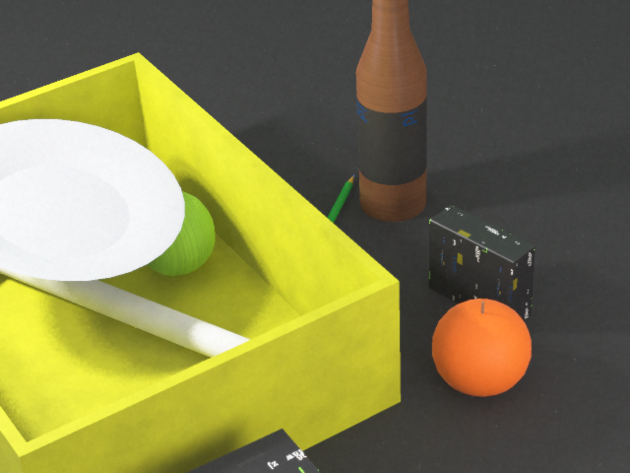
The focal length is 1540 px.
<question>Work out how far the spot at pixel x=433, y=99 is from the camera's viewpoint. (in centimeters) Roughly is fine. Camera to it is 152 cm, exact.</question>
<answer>152 cm.</answer>
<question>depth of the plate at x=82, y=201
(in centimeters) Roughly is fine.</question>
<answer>Around 127 cm.</answer>
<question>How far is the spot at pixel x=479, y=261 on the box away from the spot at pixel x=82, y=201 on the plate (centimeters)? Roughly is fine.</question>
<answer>Around 33 cm.</answer>
